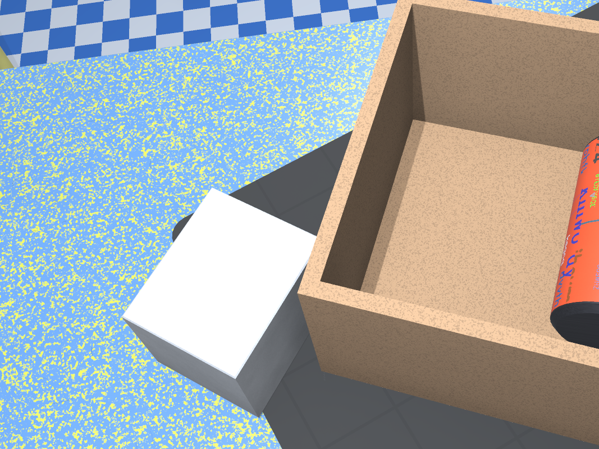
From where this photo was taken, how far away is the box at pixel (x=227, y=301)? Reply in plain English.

Seen from the camera, the box at pixel (x=227, y=301) lies at a depth of 0.467 m.

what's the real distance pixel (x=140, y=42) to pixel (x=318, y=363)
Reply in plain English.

The Euclidean distance from pixel (x=140, y=42) to pixel (x=318, y=363) measures 1.182 m.

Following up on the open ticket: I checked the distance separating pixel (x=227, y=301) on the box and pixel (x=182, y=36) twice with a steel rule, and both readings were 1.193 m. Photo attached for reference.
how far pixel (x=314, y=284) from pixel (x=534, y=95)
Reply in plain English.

In the real scene, pixel (x=314, y=284) and pixel (x=534, y=95) are separated by 0.212 m, point to point.

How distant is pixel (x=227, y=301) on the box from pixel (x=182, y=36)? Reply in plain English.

From pixel (x=227, y=301) on the box to pixel (x=182, y=36) it is 1.193 m.

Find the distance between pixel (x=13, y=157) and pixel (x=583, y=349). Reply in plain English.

Straight-line distance, pixel (x=13, y=157) to pixel (x=583, y=349): 0.43 m.

